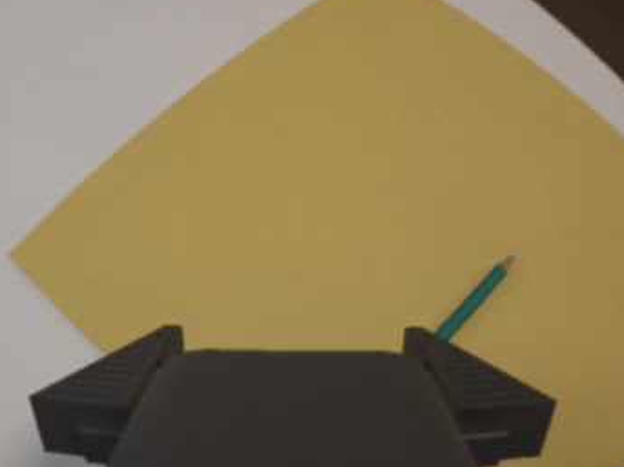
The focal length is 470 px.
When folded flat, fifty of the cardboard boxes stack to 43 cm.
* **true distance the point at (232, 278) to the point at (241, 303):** 1.3 cm
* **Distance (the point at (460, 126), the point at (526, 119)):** 5.9 cm
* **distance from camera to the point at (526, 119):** 30.1 cm
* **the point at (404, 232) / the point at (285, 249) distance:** 6.3 cm
